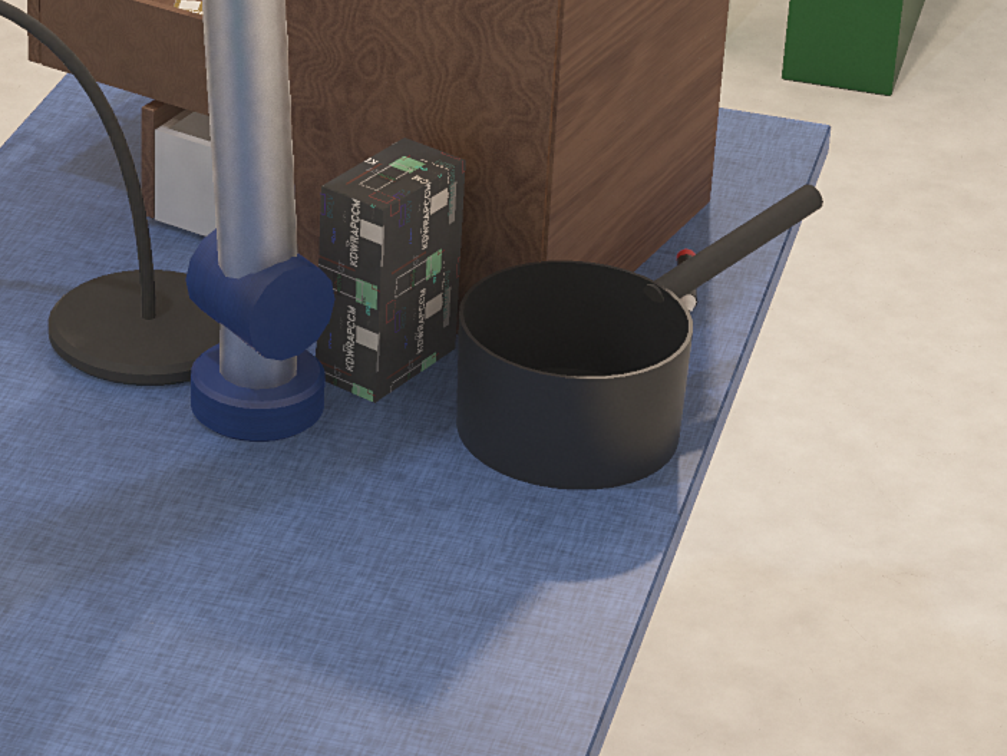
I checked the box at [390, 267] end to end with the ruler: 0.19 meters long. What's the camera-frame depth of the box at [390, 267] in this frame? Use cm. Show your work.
True size ≈ 19.0 cm (as stated)
Opposite edges: (381, 398), (395, 143)
Size in pixels = sqrt((395 - 381)^2 + (398 - 143)^2) = 255 px
Focal length ≈ 3150 px
Depth = focal length * true size / size in pixels = 3150 * 19.0 / 255 = 234.7 cm
